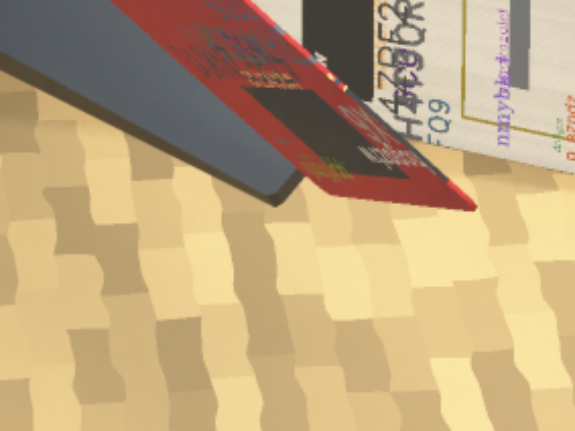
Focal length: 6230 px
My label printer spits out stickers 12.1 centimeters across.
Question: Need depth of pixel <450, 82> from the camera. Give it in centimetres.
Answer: 129.2 centimeters

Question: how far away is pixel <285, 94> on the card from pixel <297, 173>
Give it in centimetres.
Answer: 5.7 centimeters

